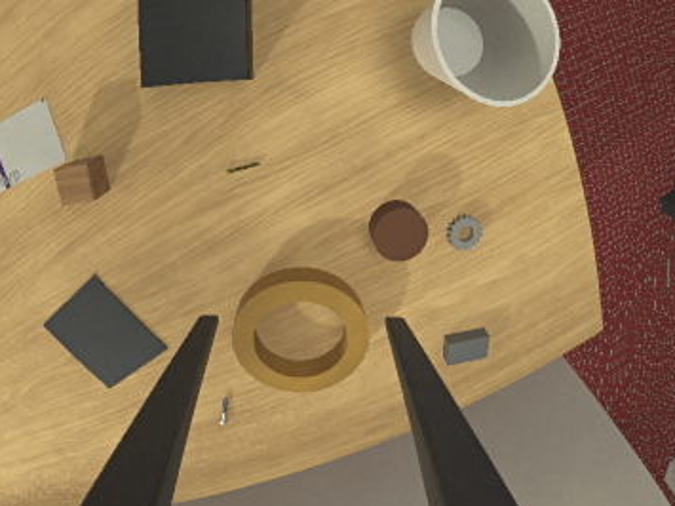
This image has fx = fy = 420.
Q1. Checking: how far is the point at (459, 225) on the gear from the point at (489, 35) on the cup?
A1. approx. 146mm

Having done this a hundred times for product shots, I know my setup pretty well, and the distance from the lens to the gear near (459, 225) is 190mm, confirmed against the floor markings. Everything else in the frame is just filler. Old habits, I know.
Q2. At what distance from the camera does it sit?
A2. 190mm

